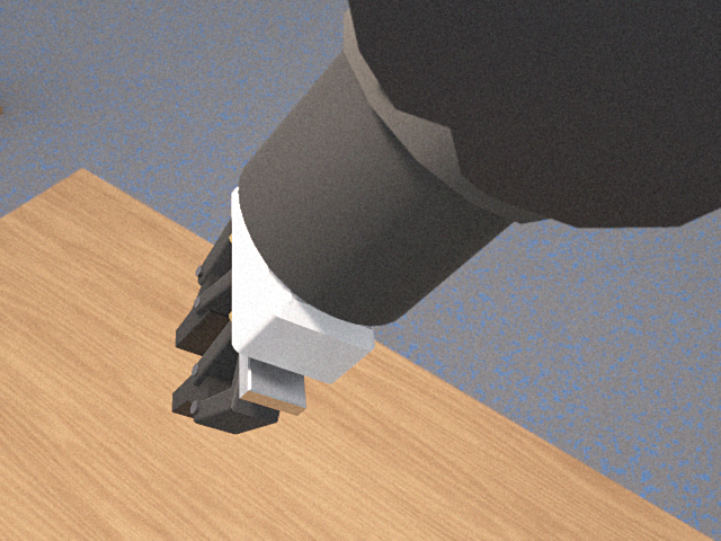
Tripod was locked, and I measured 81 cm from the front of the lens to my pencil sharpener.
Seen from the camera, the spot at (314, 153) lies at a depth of 23.6 cm.
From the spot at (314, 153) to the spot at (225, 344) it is 8.6 cm.
